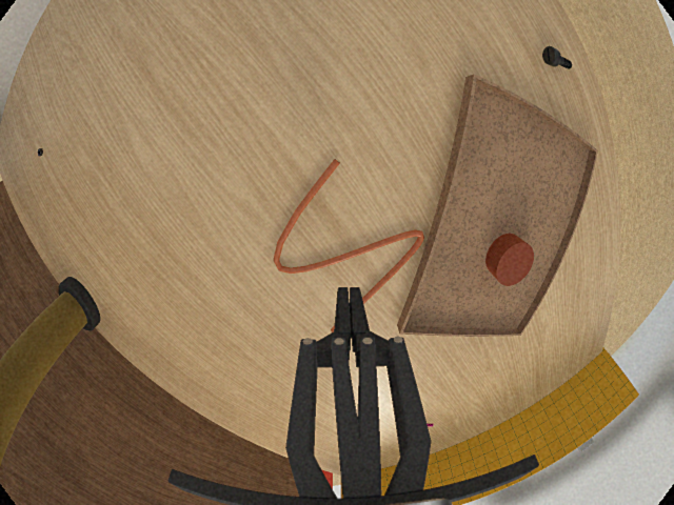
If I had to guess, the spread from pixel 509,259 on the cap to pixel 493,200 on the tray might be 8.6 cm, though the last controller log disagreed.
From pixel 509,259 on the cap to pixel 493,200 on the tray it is 5.3 cm.
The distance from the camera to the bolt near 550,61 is 11.8 cm.
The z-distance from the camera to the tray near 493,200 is 18.6 cm.
